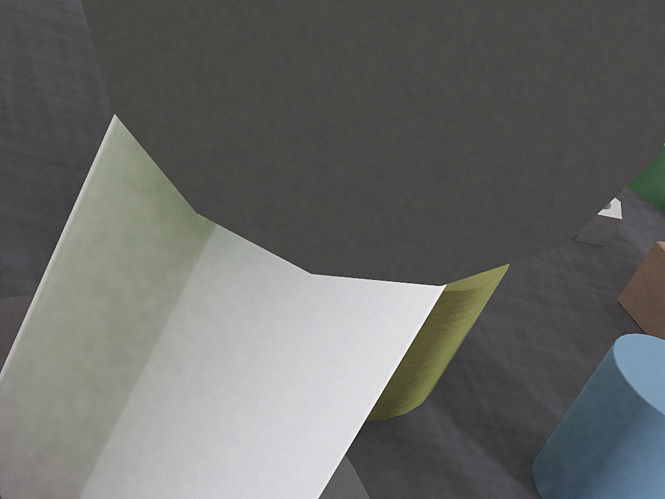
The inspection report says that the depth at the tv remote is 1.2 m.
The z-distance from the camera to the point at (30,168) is 0.475 m.
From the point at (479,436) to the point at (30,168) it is 0.155 m.
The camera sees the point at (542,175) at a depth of 0.233 m.
